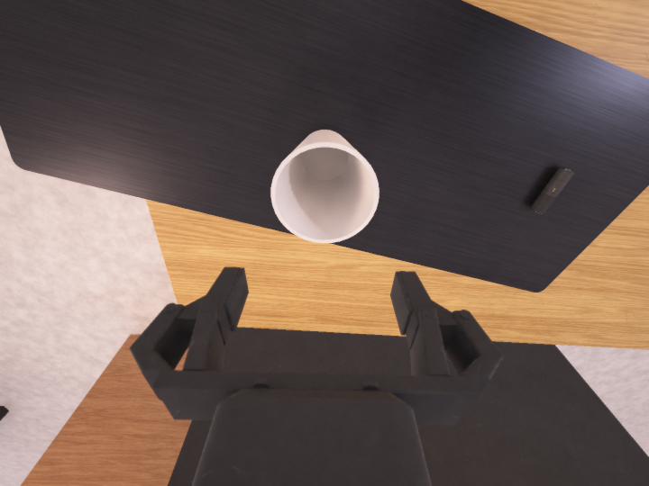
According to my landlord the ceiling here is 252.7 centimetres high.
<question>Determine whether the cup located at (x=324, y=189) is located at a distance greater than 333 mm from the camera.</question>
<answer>no</answer>
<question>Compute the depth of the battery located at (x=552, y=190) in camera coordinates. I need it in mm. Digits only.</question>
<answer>286</answer>
